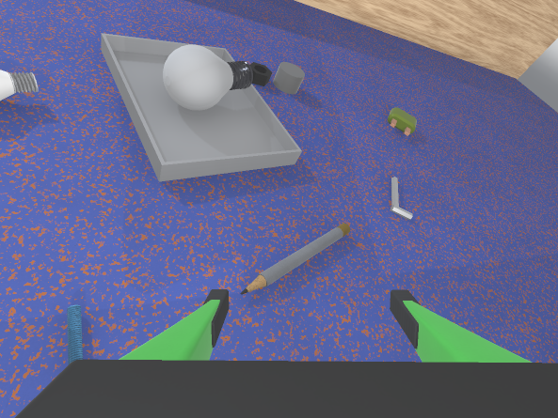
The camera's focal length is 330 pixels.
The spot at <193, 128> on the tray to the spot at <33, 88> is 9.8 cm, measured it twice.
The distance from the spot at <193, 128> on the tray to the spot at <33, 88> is 9.8 cm.
